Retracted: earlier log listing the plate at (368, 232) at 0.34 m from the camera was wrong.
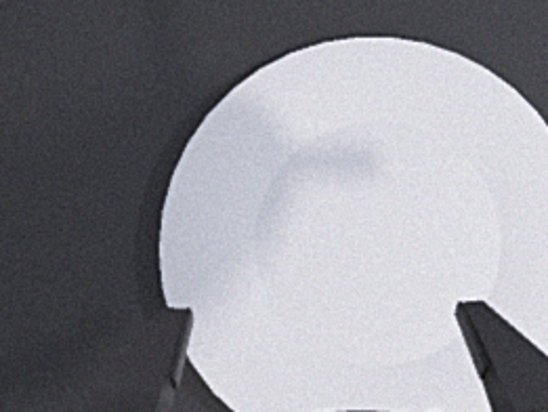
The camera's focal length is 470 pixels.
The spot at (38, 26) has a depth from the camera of 0.33 m.
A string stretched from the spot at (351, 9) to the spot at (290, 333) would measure 0.22 m.
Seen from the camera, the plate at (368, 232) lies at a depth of 0.26 m.
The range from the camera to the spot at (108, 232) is 0.28 m.
